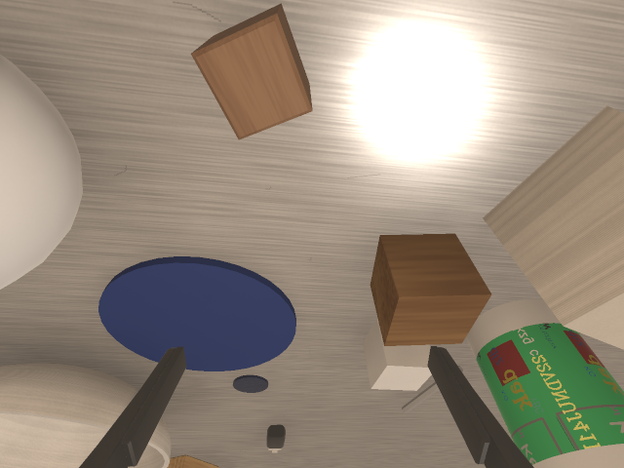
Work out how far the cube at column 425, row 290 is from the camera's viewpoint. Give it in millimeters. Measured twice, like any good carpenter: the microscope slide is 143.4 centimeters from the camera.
about 109 mm
